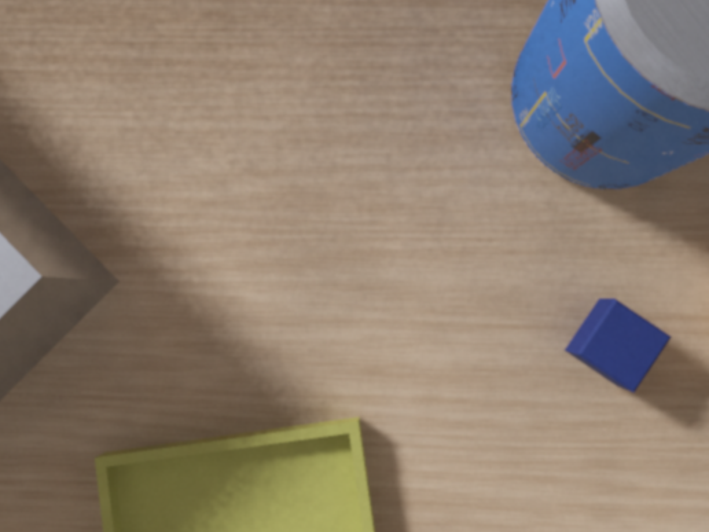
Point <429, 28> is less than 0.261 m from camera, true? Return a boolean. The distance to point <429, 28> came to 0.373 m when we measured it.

False.

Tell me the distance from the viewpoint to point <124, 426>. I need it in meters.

0.372 m.

